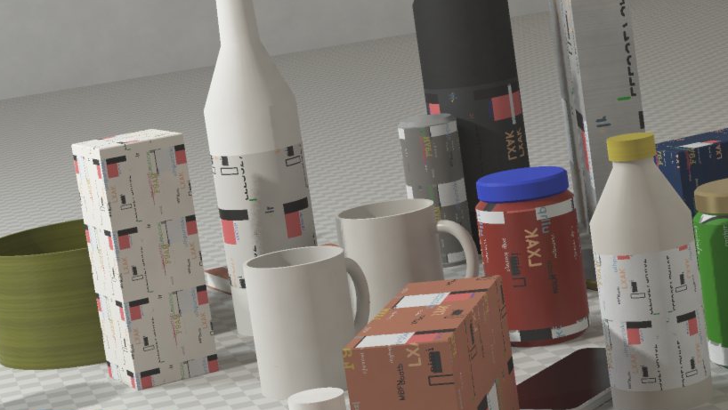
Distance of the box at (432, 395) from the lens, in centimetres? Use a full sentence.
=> Relative to the camera, the box at (432, 395) sits at a depth of 118.4 centimetres.
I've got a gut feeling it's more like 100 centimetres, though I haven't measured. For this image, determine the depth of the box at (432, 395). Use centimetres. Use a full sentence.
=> The camera sees the box at (432, 395) at a depth of 118.4 centimetres.
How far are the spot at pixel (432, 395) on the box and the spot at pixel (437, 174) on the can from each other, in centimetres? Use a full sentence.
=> As the crow flies, the spot at pixel (432, 395) on the box to the spot at pixel (437, 174) on the can is 71.4 centimetres.
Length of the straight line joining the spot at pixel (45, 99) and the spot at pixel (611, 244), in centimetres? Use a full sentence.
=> Measured in 3D, the distance from the spot at pixel (45, 99) to the spot at pixel (611, 244) is 303.1 centimetres.
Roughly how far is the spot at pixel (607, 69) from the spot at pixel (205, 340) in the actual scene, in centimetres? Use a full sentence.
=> As the crow flies, the spot at pixel (607, 69) to the spot at pixel (205, 340) is 45.6 centimetres.
